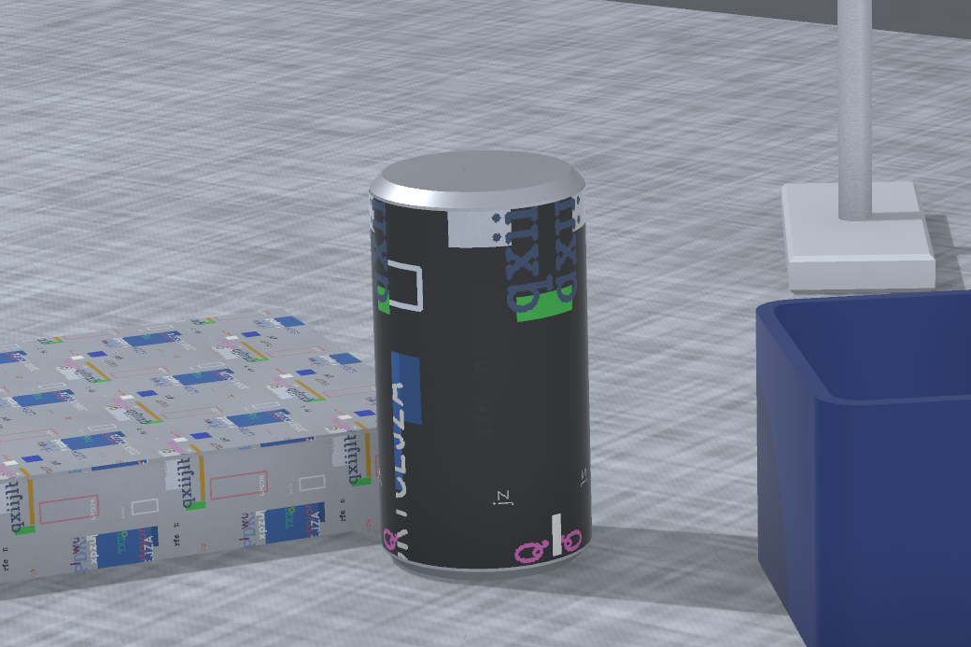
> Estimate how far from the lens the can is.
Maybe 1259 millimeters.
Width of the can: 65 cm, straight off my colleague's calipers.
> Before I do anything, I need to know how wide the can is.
It looks closer to 65 millimeters, so I'd double-check that 65 cm.
